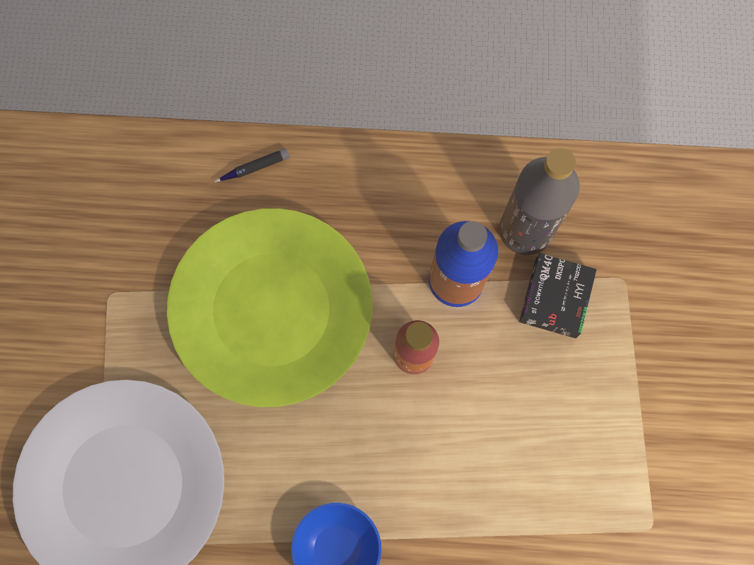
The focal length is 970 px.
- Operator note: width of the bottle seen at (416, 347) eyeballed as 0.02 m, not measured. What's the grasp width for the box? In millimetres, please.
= 73
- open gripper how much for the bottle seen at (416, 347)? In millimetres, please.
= 46
